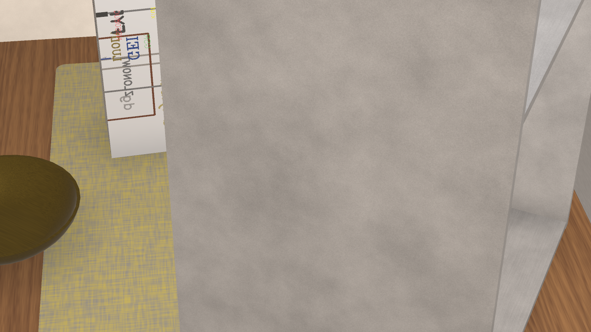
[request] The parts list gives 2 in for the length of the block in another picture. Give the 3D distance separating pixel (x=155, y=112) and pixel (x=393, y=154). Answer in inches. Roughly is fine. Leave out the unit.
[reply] 18
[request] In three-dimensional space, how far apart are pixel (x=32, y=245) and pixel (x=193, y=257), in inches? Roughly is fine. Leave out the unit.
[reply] 10
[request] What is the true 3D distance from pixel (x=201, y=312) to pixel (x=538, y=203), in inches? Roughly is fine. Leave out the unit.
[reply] 14
